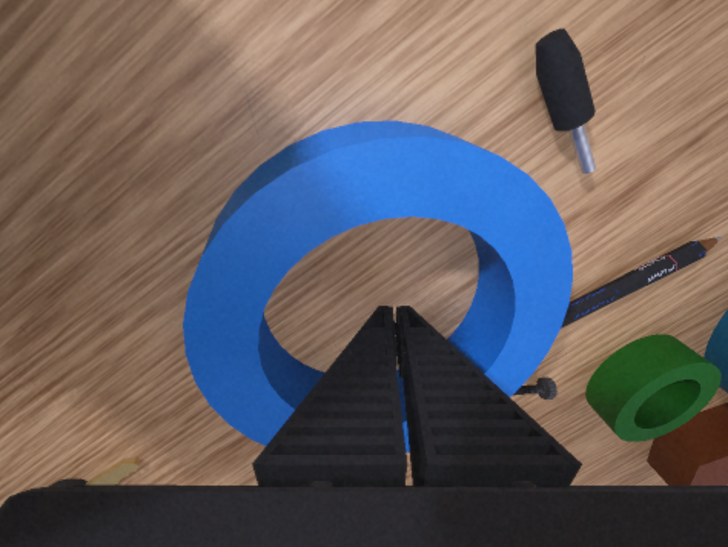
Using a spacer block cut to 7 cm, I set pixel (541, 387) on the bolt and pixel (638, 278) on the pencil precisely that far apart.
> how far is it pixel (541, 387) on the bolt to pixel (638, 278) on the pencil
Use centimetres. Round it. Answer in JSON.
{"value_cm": 7}
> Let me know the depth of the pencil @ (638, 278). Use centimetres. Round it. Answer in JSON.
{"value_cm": 16}
